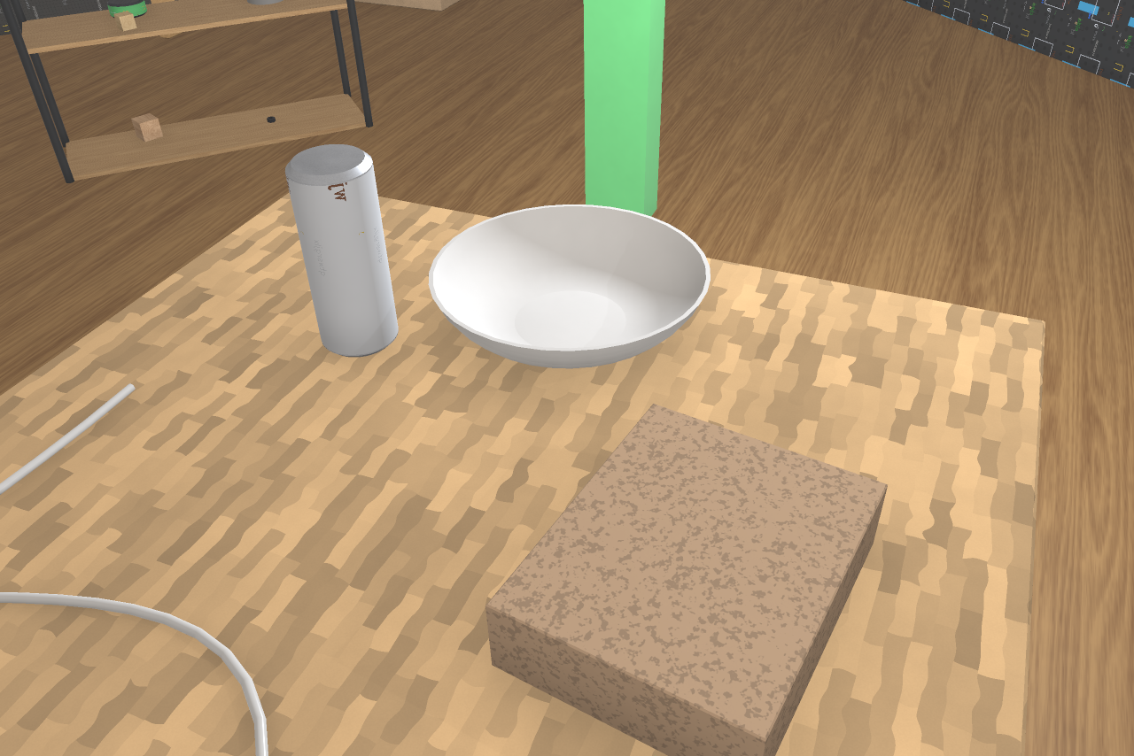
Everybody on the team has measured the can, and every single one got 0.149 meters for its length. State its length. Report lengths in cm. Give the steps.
True size = 14.9 cm, as given
So the length is 14.9 cm.
